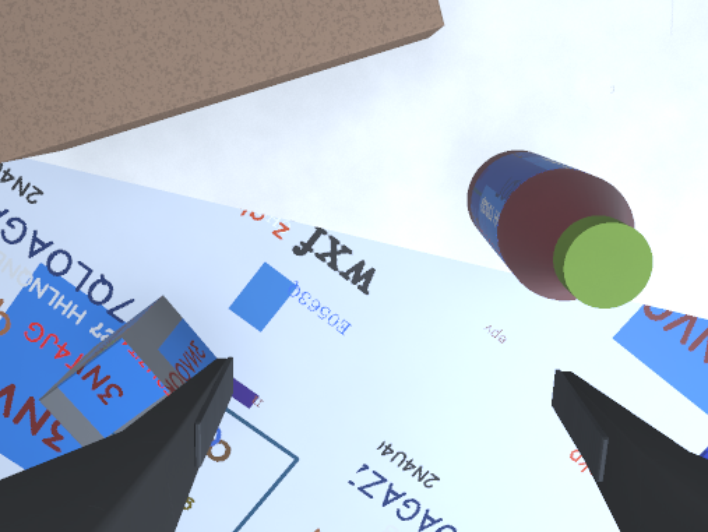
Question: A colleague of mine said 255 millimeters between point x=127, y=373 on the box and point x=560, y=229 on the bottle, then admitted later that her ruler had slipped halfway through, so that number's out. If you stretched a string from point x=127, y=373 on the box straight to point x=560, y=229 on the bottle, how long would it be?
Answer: In the real scene, point x=127, y=373 on the box and point x=560, y=229 on the bottle are separated by 207 millimeters, point to point.

